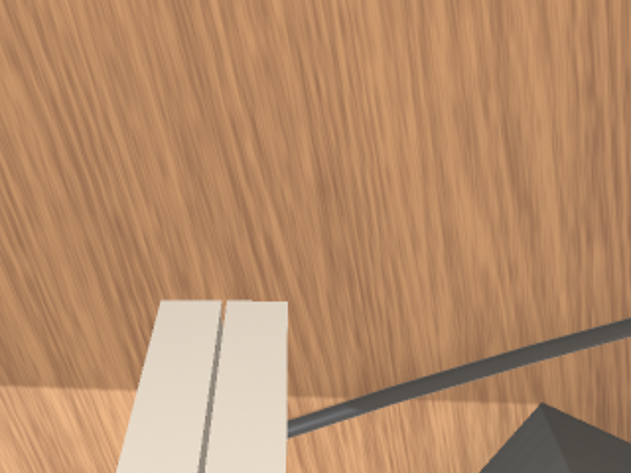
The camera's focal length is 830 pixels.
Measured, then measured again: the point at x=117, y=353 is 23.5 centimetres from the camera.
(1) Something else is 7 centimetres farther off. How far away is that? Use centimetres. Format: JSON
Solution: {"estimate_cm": 30.5}
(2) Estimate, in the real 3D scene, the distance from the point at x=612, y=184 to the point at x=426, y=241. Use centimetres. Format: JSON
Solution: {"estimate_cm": 4.9}
